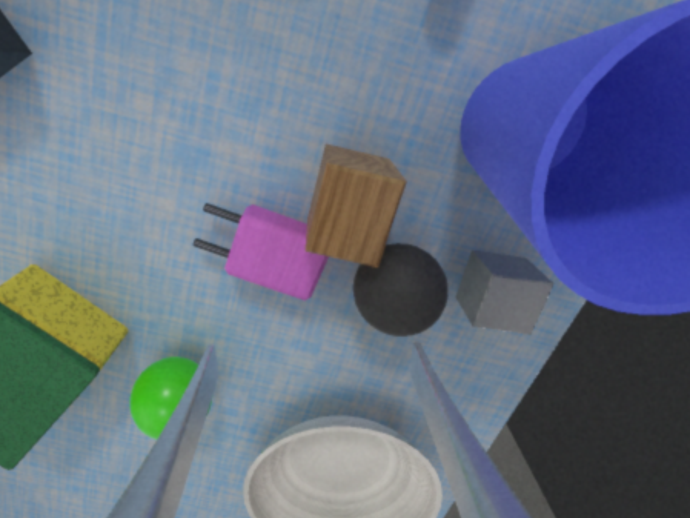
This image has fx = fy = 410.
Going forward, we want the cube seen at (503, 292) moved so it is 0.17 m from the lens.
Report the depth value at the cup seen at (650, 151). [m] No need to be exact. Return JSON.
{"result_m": 0.16}
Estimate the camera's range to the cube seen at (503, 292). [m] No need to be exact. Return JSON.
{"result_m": 0.19}
